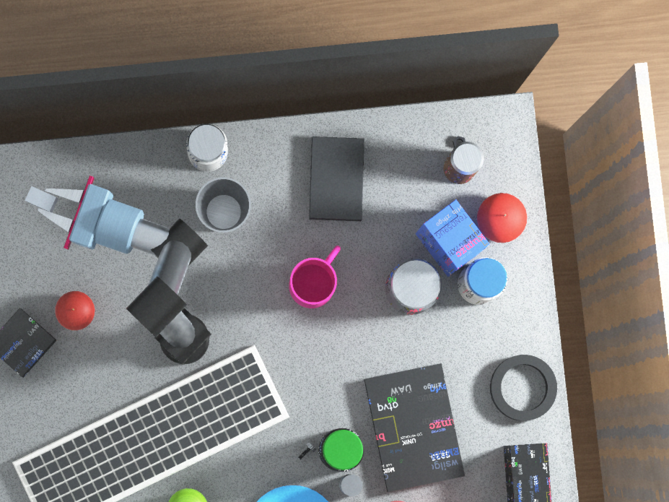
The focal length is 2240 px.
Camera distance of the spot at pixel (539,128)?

4.39 m

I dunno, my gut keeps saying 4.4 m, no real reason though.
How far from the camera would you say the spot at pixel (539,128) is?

4.39 m

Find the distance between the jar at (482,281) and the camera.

3.53 m

